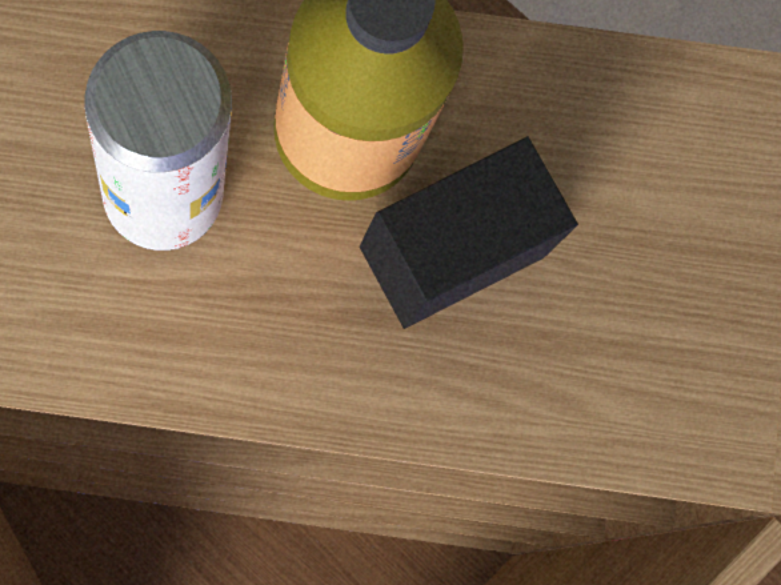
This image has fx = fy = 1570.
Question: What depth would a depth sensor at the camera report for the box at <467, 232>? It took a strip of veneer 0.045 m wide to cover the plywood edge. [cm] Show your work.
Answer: True span ≈ 4.7 cm
Edges: (440, 180), (492, 282)
Span in pixels = sqrt((492 - 440)^2 + (282 - 180)^2) = 114 px
Depth = focal length * true span / span in pixels = 1570 * 4.7 / 114 = 64.7 cm
